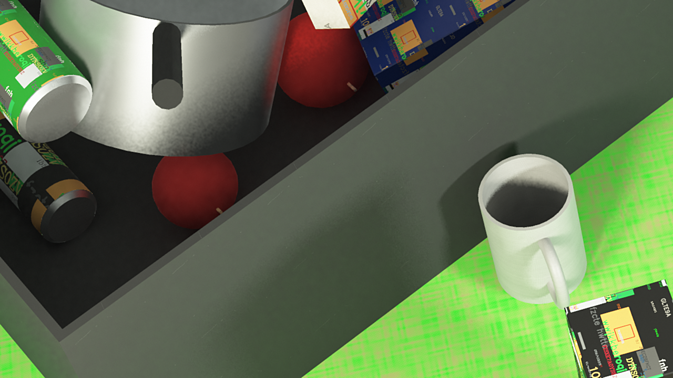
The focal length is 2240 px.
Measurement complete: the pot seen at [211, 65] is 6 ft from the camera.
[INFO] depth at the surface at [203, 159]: 6 ft
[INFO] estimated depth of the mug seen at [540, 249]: 6 ft
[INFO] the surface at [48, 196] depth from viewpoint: 6 ft
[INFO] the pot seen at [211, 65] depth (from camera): 6 ft
